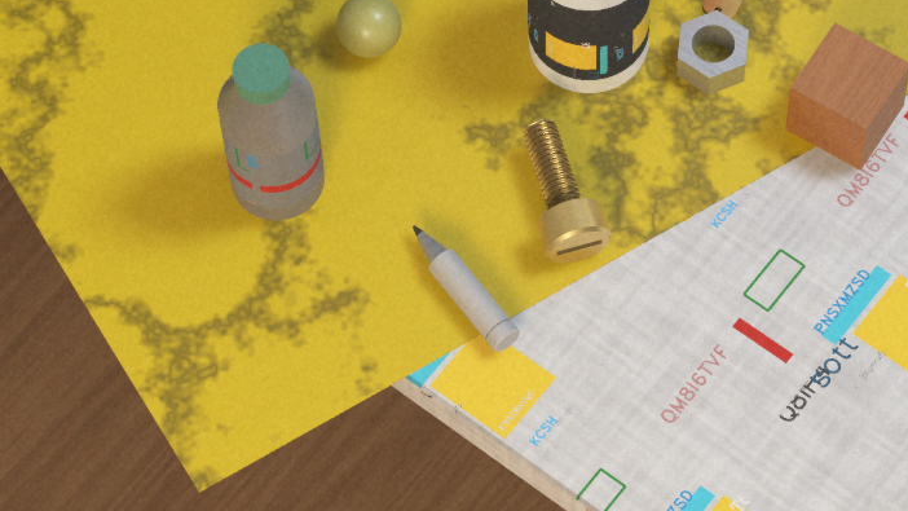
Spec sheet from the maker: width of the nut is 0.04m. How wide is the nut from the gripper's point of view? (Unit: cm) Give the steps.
True size ≈ 4.0 cm (your figure)
No estimate is needed, so the answer is 4.0 cm.
